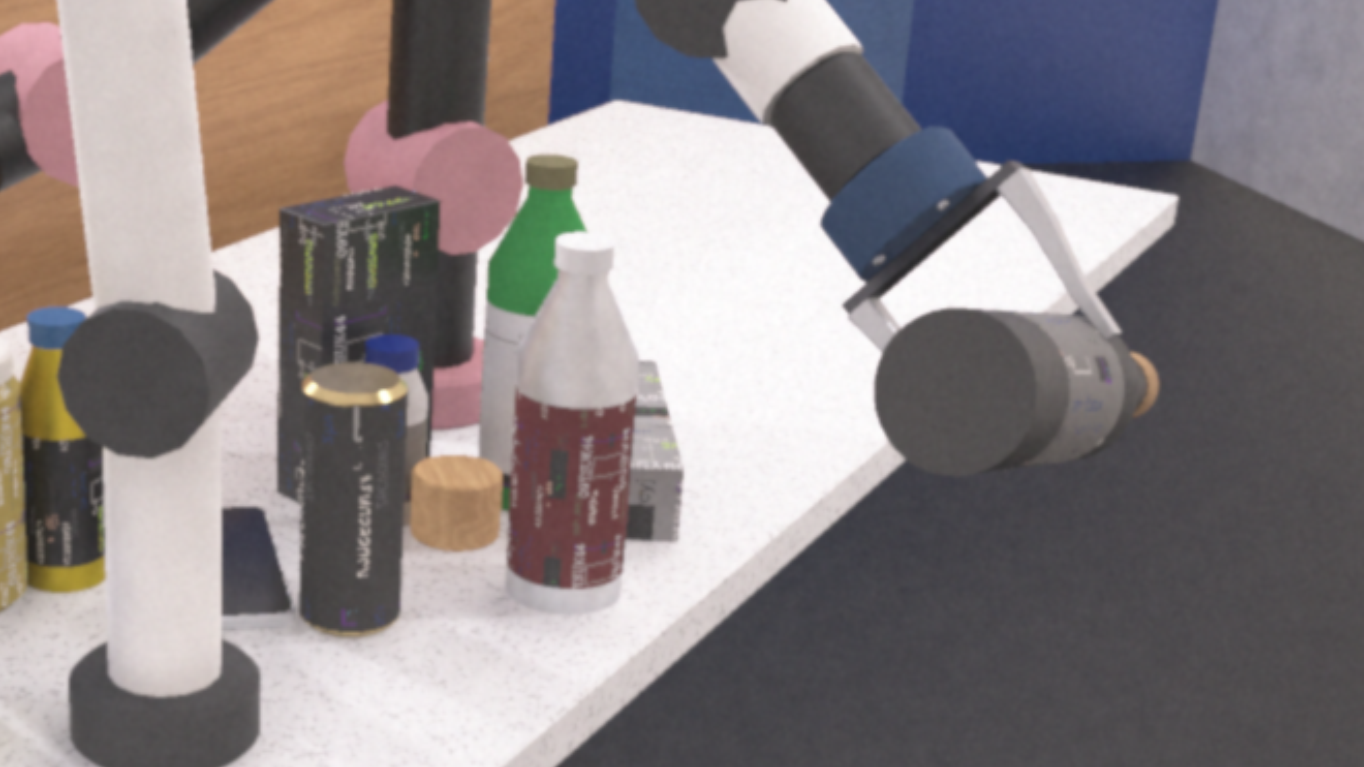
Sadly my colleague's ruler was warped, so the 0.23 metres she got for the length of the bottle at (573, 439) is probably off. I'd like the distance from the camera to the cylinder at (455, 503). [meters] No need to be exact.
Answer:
1.19 metres
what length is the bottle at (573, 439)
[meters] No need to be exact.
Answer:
0.2 metres
